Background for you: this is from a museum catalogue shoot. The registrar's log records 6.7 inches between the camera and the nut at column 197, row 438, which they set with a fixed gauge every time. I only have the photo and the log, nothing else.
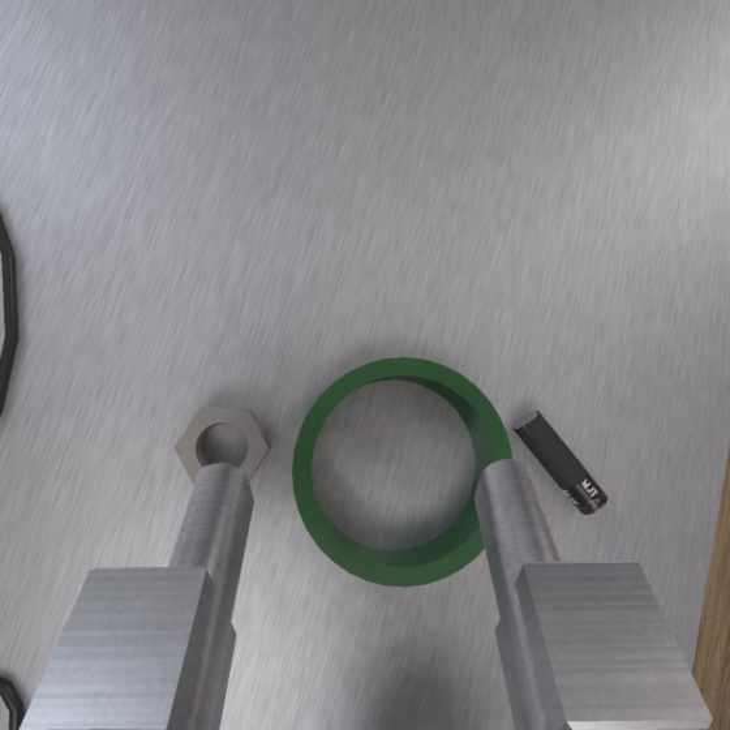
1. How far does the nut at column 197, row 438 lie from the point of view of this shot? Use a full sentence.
The nut at column 197, row 438 sits 6.7 inches from the camera.
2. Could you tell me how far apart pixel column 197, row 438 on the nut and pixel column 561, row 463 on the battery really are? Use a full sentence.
The distance from pixel column 197, row 438 on the nut to pixel column 561, row 463 on the battery is 5.6 inches.
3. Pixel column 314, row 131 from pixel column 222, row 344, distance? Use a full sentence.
The distance from pixel column 314, row 131 to pixel column 222, row 344 is 4 inches.
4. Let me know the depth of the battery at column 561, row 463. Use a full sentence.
The battery at column 561, row 463 is at a depth of 7.5 inches.
